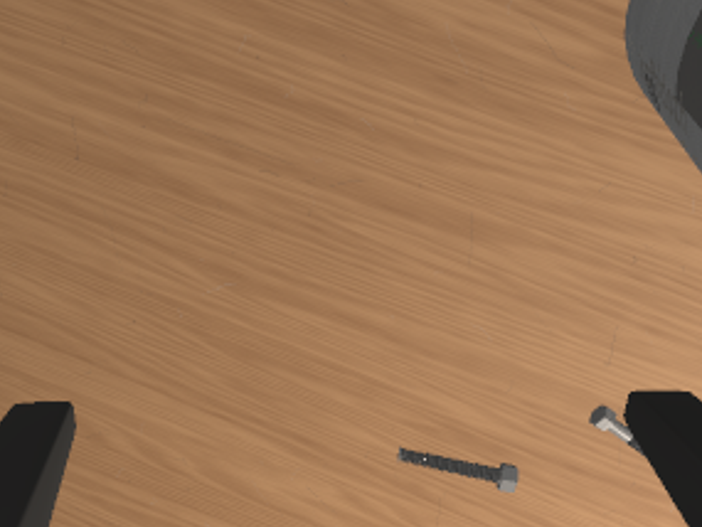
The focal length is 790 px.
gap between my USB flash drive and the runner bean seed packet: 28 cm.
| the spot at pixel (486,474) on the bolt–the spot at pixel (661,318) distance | 7 cm |
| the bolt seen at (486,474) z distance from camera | 25 cm |
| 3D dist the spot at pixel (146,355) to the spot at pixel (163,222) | 5 cm |
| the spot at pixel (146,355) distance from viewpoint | 25 cm |
